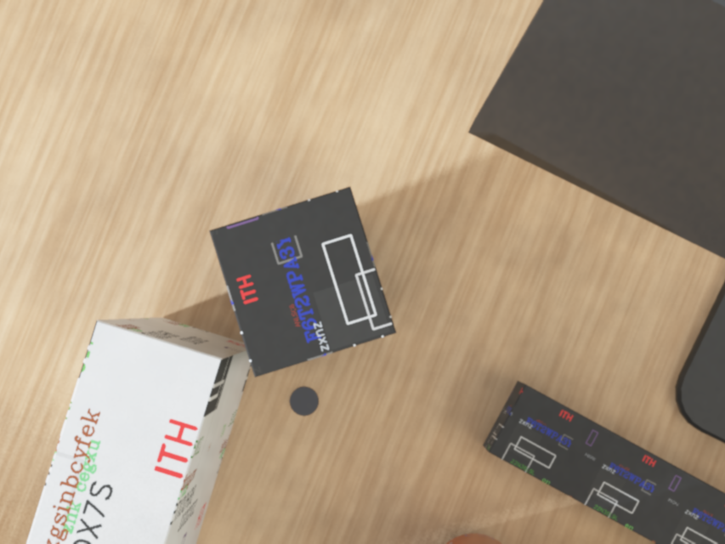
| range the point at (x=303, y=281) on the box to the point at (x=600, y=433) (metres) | 0.246 |
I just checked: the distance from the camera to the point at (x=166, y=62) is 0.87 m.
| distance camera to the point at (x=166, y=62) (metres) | 0.87 |
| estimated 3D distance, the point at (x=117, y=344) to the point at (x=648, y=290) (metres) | 0.371 |
